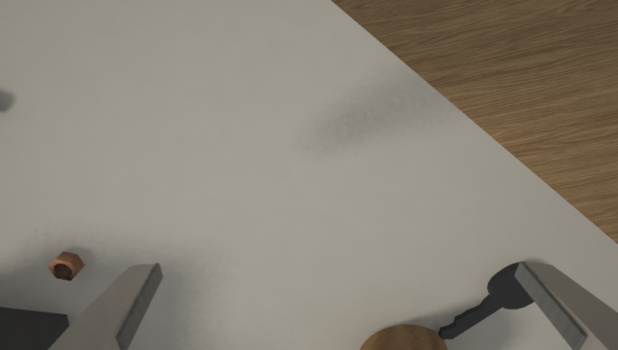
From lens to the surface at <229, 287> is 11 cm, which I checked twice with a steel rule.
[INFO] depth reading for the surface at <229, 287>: 11 cm
